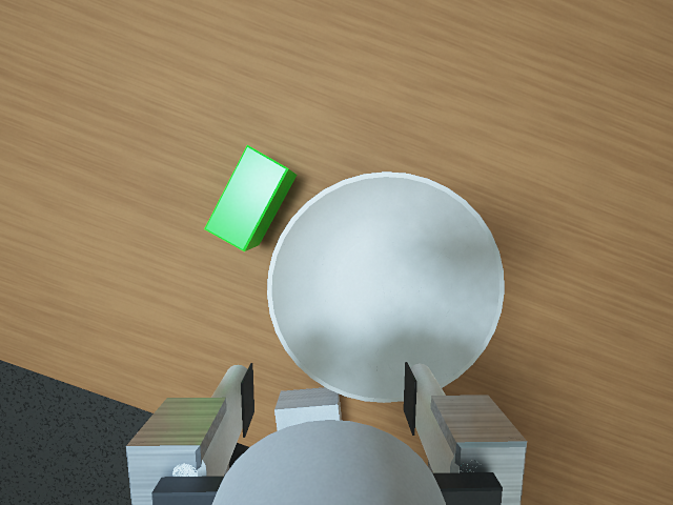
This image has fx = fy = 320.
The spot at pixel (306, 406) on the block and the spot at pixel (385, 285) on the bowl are 11 cm apart.
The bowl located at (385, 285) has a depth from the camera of 25 cm.
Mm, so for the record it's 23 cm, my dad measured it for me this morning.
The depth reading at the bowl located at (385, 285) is 23 cm.
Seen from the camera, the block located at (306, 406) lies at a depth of 22 cm.
